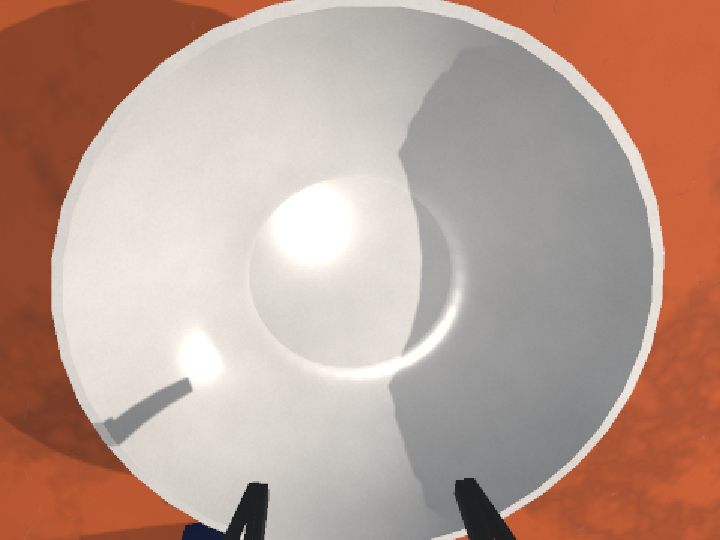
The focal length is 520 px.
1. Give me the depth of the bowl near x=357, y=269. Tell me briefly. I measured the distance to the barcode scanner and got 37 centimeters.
18.7 centimeters or so.
